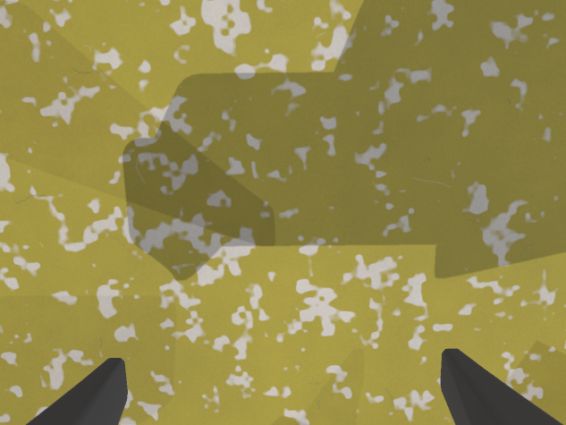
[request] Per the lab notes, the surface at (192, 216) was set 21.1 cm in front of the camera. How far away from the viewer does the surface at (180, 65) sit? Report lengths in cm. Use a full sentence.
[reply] The z-distance from the camera to the surface at (180, 65) is 19.8 cm.
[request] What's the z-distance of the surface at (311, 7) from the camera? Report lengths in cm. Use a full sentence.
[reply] Along the camera's viewing axis, the surface at (311, 7) is 19.2 cm out.
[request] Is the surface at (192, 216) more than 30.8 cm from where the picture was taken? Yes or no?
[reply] no
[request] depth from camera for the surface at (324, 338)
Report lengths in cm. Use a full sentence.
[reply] The depth of the surface at (324, 338) is 22.2 cm.
